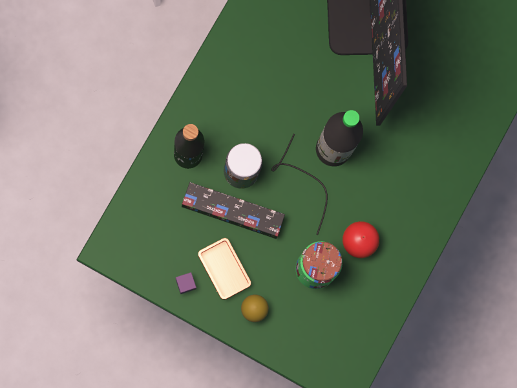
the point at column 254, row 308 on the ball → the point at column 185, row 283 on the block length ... 0.5 ft
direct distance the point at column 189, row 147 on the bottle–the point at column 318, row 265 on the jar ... 1.1 ft
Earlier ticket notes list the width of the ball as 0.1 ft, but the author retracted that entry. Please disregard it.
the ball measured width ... 0.2 ft
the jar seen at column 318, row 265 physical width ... 0.3 ft
